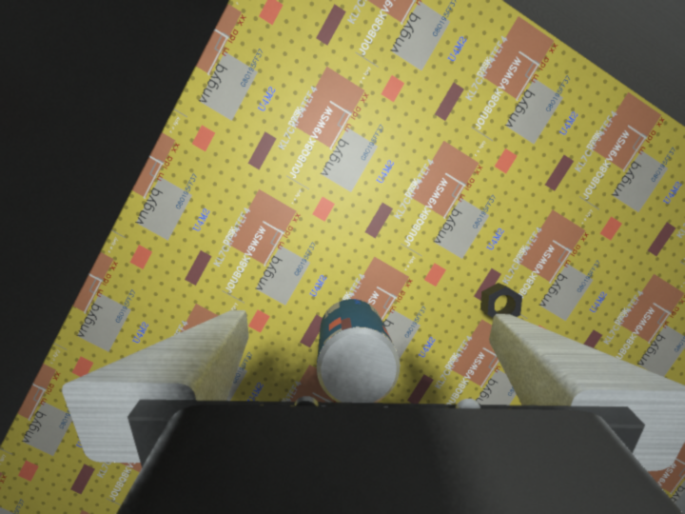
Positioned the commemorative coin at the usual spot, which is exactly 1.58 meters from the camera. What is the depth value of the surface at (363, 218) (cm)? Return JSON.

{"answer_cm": 40}

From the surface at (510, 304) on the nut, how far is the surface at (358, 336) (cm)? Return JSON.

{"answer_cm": 21.2}

